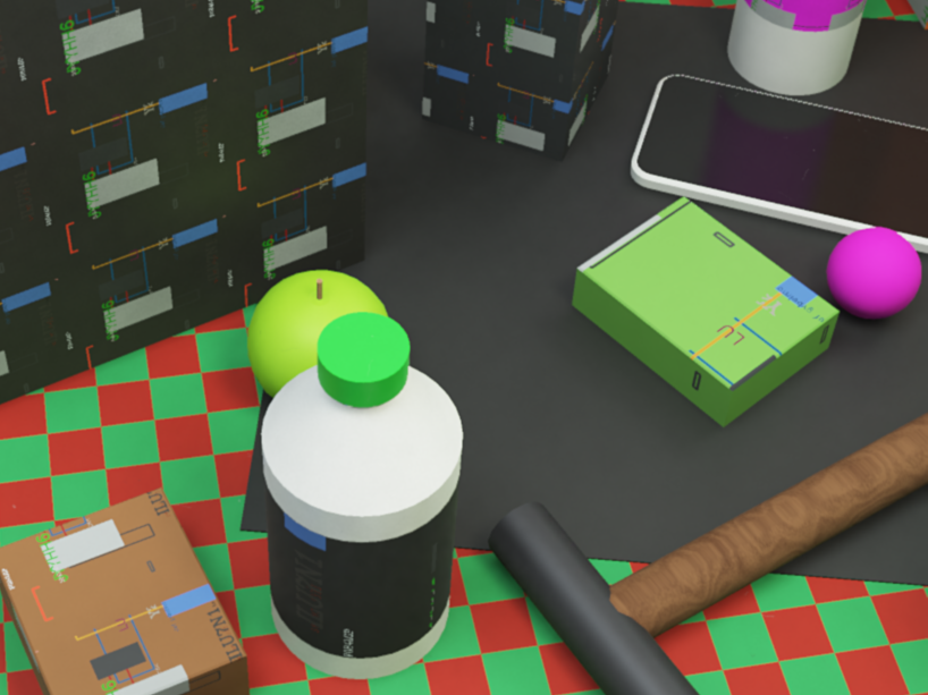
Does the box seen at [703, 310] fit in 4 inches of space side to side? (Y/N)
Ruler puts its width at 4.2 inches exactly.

N.

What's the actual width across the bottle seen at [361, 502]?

The width across the bottle seen at [361, 502] works out to 3 inches.

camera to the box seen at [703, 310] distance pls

The box seen at [703, 310] sits 35.2 inches from the camera.

